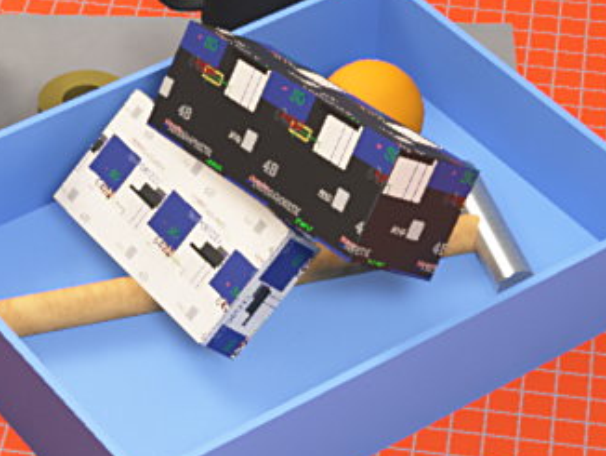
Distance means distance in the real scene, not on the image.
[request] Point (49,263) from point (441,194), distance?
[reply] About 0.3m.
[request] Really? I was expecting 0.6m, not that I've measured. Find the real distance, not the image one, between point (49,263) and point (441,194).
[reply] About 0.3m.
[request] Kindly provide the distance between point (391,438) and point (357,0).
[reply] About 0.4m.
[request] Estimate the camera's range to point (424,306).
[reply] About 1.6m.
